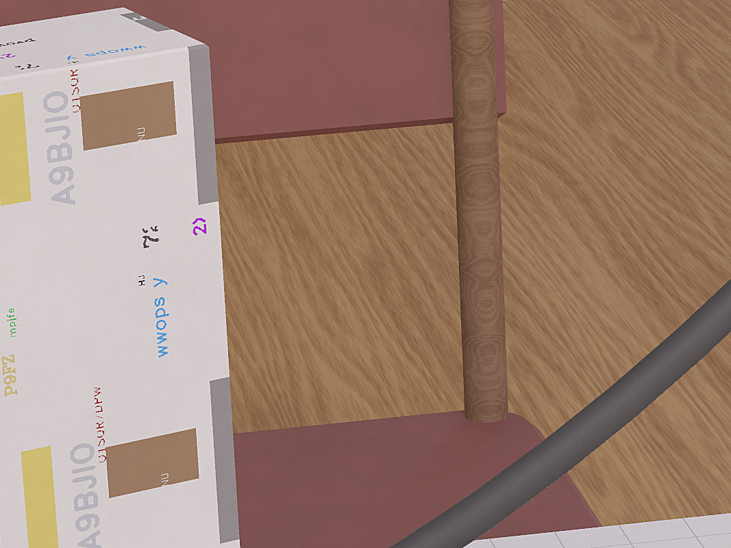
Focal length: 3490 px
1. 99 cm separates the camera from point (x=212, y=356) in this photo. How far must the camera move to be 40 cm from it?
59 cm
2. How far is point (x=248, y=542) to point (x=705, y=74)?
about 313.9 cm
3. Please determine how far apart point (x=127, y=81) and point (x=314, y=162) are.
about 390.3 cm
